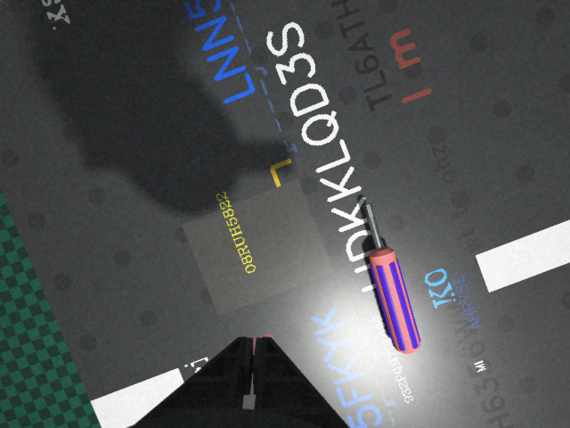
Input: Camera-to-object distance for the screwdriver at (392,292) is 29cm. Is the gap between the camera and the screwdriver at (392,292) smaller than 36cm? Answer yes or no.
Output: Yes
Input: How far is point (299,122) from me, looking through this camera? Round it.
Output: 31cm
